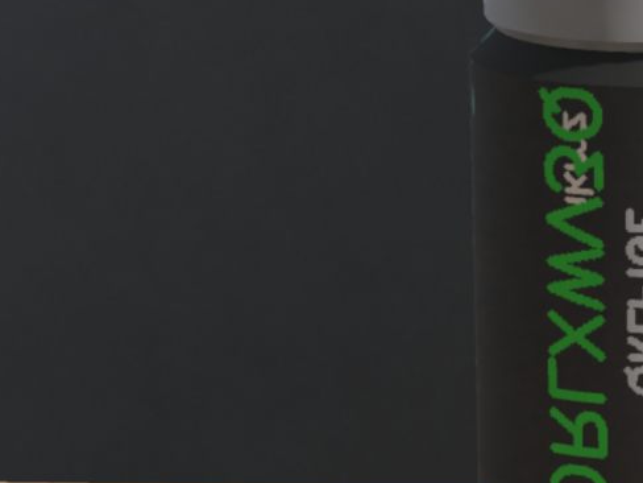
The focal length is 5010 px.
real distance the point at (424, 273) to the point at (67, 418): 0.14 meters.
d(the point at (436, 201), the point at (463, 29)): 0.05 meters.
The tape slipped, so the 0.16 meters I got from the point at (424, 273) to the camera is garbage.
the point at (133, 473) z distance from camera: 1.51 meters.
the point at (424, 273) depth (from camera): 1.44 meters.
